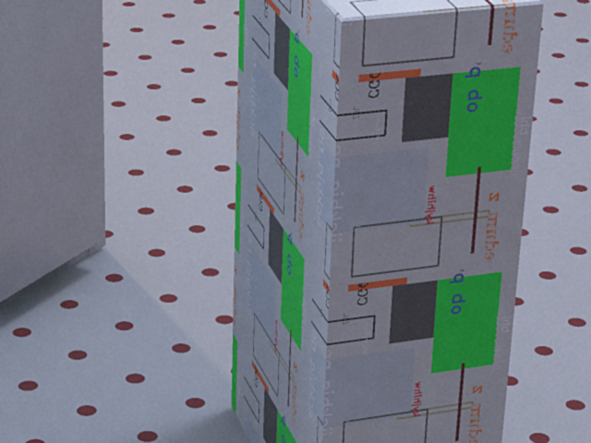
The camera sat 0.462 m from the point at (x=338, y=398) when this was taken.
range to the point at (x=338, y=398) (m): 0.462
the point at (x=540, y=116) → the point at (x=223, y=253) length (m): 0.168
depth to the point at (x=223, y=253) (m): 0.63
